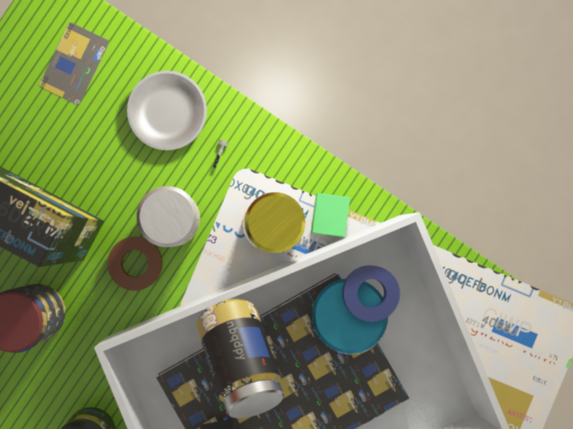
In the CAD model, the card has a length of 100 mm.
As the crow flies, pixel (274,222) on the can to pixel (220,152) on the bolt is 180 mm.
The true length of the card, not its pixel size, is 100 mm.
